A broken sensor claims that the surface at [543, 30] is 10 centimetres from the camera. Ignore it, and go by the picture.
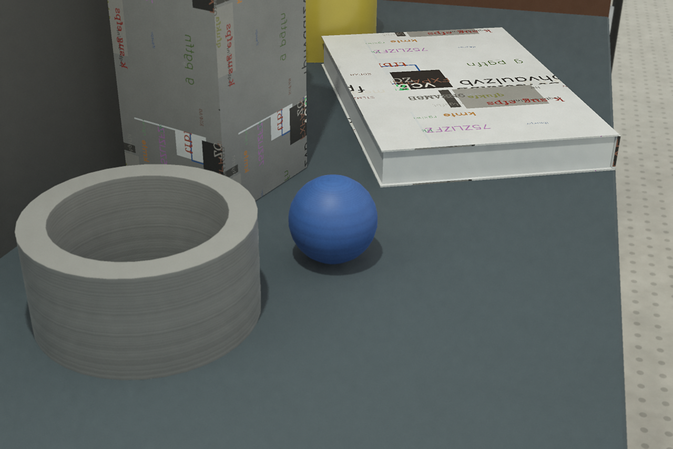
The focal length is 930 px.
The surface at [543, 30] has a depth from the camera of 78 centimetres.
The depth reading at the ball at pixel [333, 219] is 43 centimetres.
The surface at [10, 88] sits 44 centimetres from the camera.
